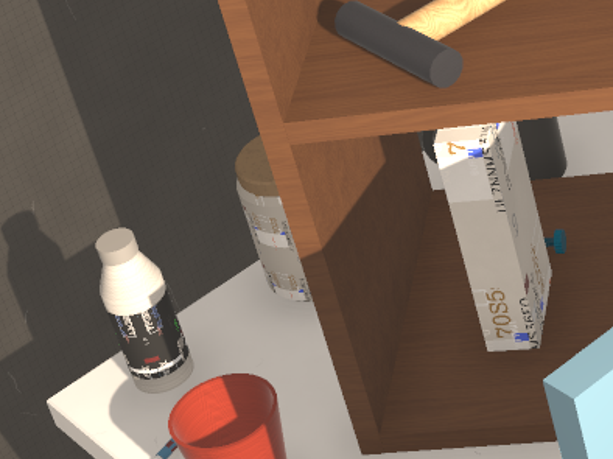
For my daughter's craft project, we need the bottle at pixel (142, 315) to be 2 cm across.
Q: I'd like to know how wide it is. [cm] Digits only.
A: 5
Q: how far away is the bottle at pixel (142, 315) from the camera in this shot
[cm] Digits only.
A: 155
